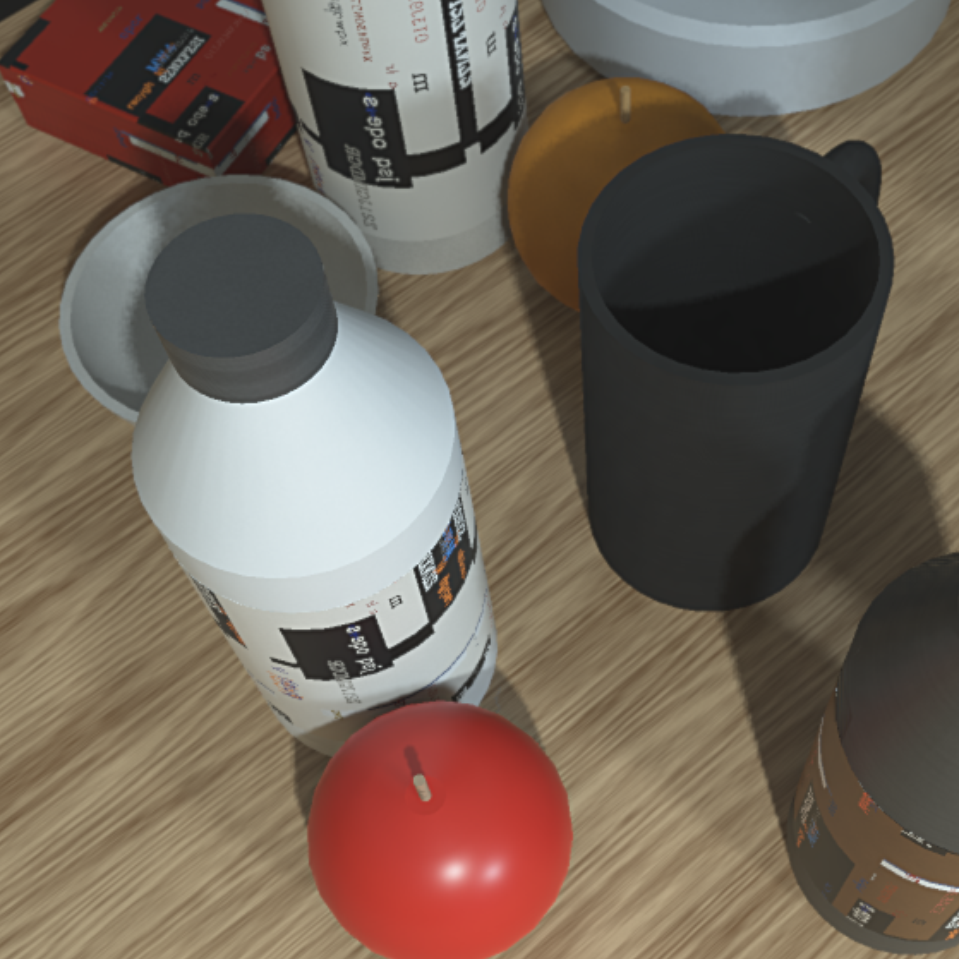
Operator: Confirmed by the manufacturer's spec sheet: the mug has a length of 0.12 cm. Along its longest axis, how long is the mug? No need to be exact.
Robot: It looks closer to 0.12 m, so I'd double-check that 0.12 cm.
